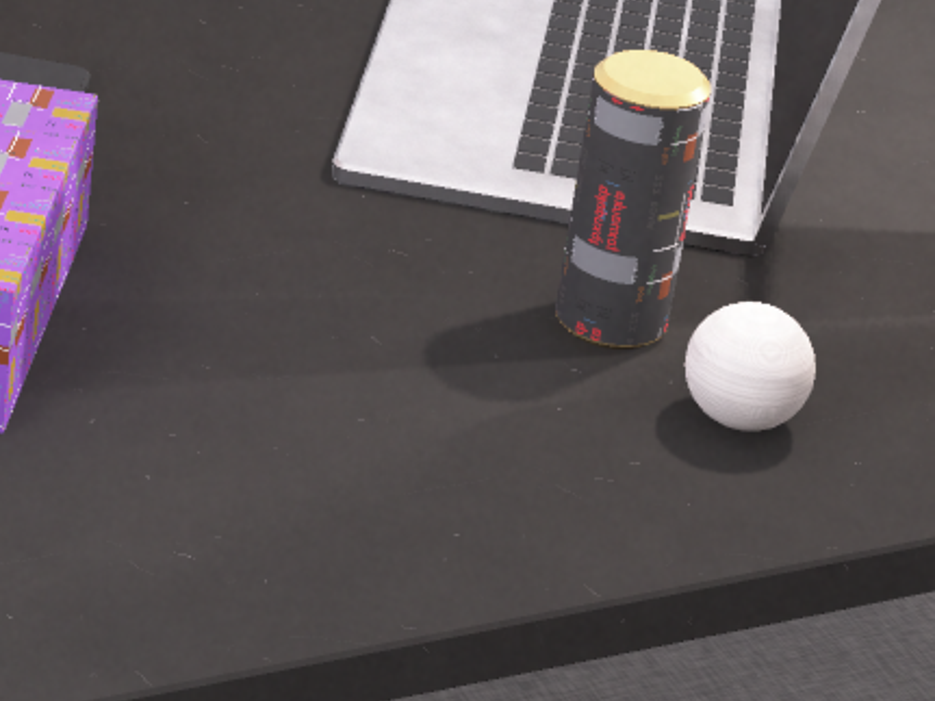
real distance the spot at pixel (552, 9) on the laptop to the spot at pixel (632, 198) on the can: 0.3 metres.
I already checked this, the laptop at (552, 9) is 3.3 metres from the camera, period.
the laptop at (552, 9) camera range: 3.3 metres.
